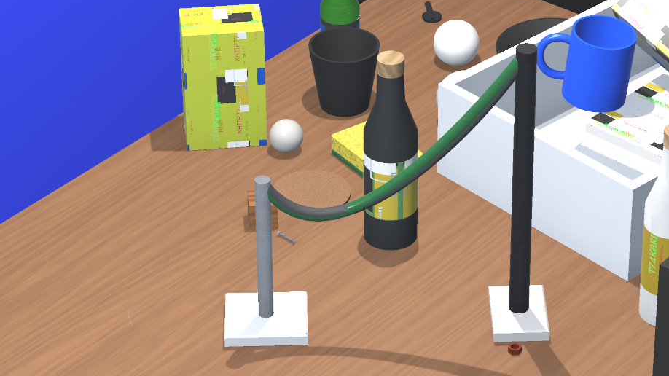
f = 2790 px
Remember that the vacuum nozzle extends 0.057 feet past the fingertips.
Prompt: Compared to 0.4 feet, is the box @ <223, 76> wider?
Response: no

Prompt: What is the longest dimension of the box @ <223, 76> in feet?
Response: ~0.6 feet

